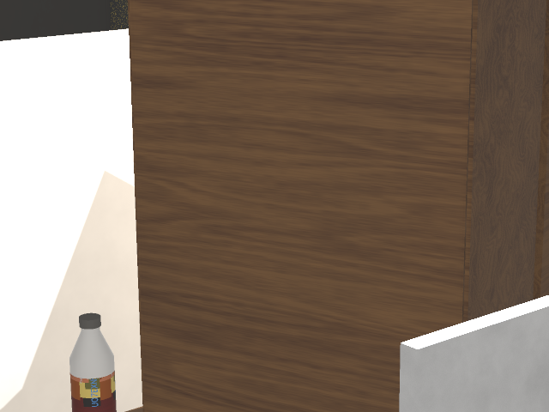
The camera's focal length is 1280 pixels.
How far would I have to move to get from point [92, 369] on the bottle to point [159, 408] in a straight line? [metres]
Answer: 0.2m
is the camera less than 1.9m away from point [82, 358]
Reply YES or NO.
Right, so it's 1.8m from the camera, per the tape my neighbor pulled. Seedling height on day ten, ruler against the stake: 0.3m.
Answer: YES
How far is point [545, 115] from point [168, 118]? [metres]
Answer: 0.5m
